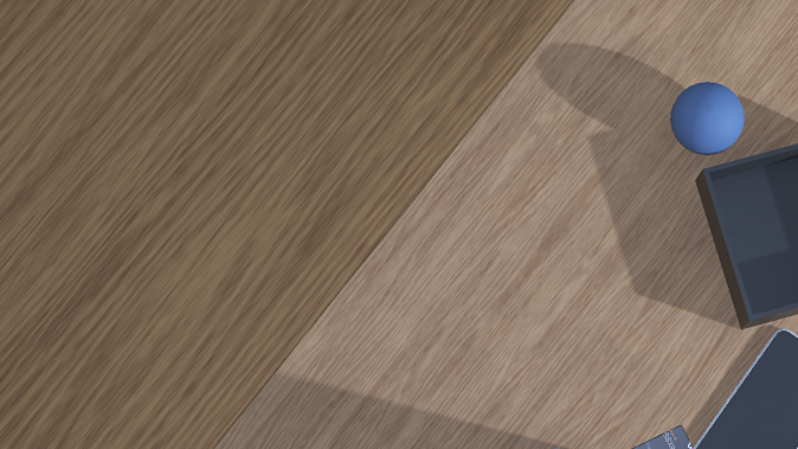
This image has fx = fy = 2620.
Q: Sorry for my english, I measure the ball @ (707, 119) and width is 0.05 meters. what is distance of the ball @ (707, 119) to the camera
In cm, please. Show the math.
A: True size = 5.0 cm (your figure)
Endpoints: (674, 102), (739, 134)
Size in pixels = √((739 - 674)² + (134 - 102)²) = 72 px
Depth = focal length × true size / size in pixels = 2620 × 5.0 / 72 = 181.9 cm
